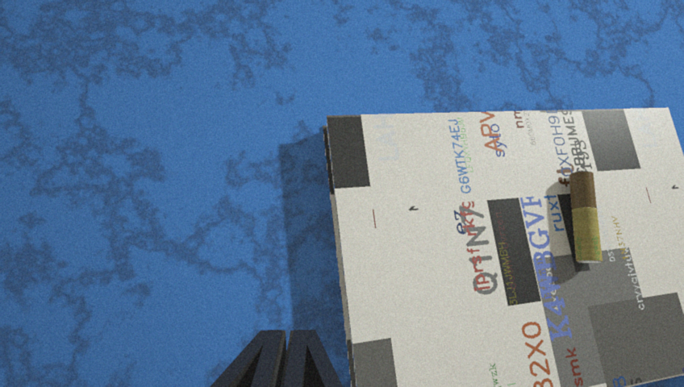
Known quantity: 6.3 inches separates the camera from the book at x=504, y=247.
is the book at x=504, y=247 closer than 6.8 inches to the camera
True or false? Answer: true
